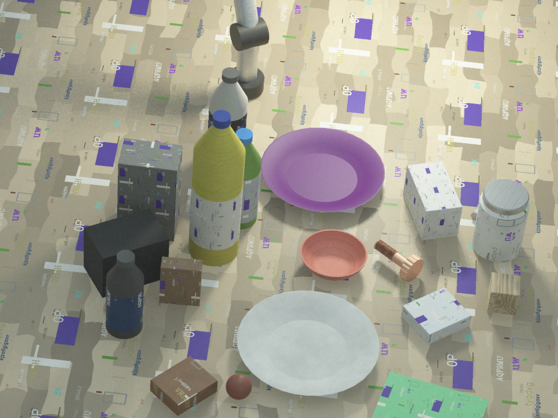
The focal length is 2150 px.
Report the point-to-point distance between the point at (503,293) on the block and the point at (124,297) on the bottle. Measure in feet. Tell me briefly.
Close to 2.1 feet.
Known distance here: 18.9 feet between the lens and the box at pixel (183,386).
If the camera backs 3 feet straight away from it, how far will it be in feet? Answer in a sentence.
It works out to 21.9 feet.
